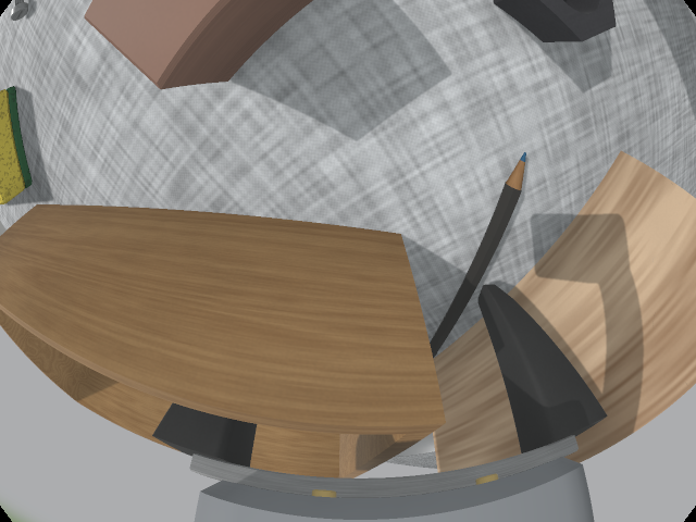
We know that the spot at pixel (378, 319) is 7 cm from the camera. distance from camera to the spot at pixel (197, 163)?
9 cm
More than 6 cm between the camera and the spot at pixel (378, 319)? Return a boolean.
True
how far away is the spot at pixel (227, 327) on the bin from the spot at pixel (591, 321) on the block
13 cm
